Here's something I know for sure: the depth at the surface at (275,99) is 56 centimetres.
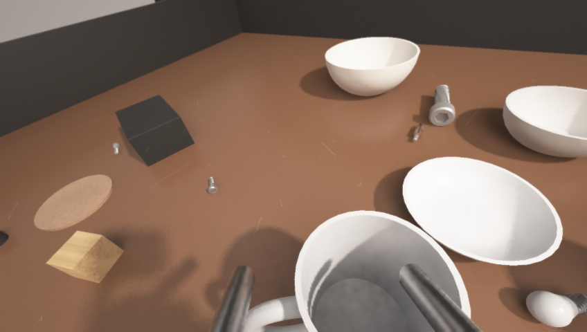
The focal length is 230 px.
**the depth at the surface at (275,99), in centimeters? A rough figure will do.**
56 centimetres, going by the figure you gave.

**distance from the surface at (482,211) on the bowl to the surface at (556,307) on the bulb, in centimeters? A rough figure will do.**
Straight line: 11 centimetres.

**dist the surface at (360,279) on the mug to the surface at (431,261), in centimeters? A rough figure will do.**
Straight line: 11 centimetres.

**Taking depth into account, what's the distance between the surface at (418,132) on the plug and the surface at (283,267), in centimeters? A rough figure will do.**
I get 30 centimetres.

